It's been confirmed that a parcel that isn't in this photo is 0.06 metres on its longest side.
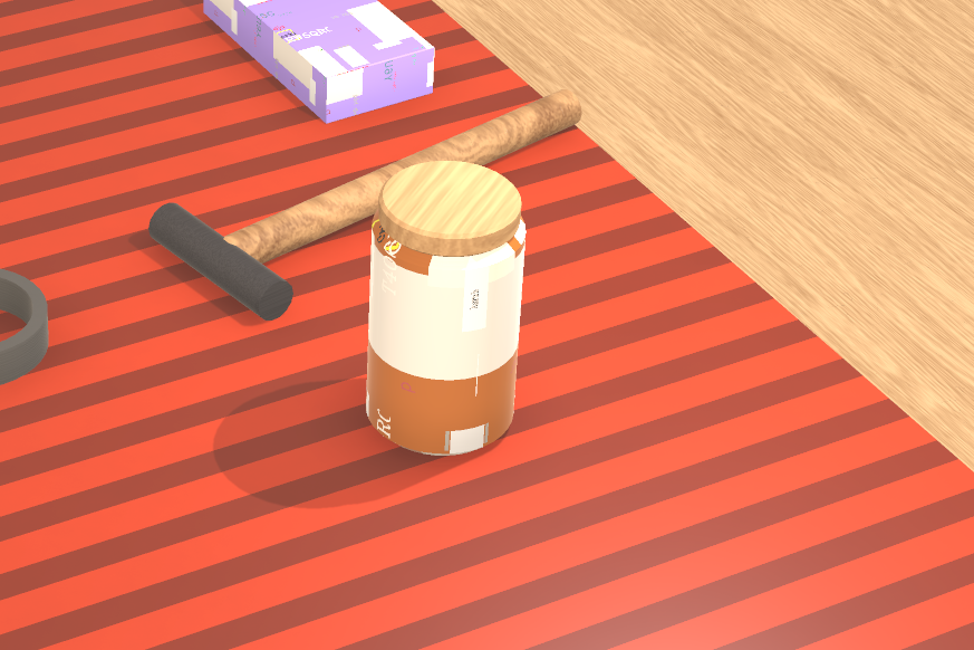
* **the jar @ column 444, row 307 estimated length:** 0.17 metres
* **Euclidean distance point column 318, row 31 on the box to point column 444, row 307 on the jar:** 0.43 metres
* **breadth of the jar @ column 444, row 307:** 0.08 metres
